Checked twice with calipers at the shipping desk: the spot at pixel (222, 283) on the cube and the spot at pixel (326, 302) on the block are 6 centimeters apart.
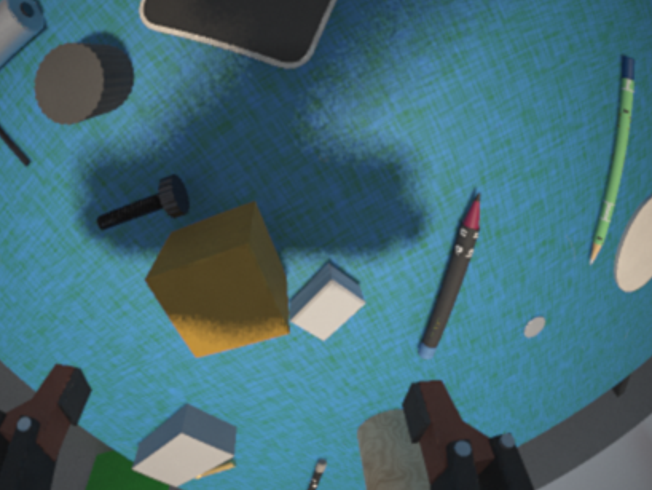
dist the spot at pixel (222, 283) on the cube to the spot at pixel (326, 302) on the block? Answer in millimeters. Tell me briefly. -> The answer is 60mm.
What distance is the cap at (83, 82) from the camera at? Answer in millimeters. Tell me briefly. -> Depth: 96mm.
